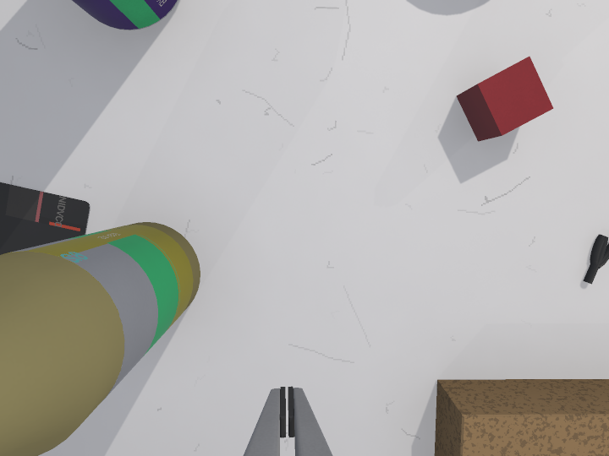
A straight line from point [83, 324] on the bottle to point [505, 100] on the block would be 17.8cm long.
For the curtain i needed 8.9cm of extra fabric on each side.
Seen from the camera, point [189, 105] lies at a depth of 20.3cm.
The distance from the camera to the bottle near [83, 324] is 10.3cm.
